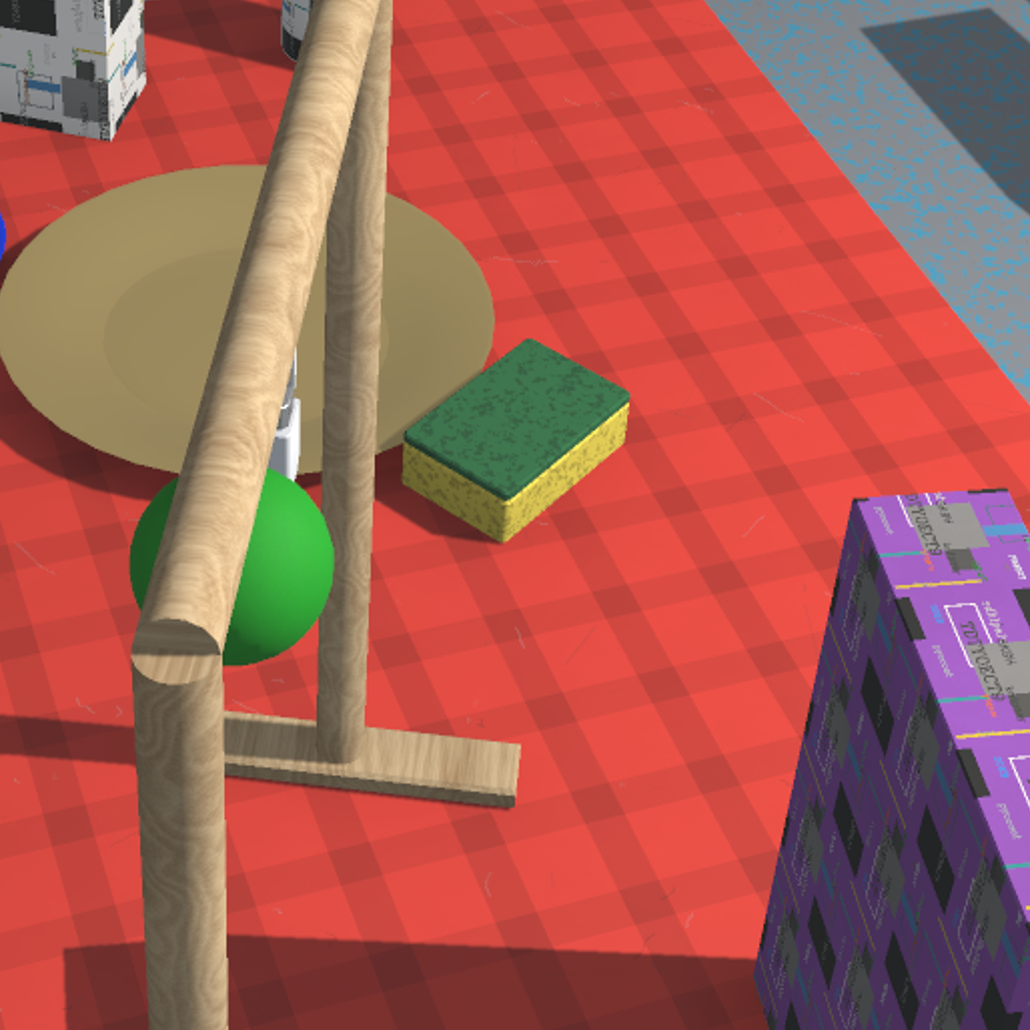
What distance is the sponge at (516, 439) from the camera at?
I'd estimate 1.21 meters.
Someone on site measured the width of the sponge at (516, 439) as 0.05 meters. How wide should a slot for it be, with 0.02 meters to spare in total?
That would be 0.07 meters.
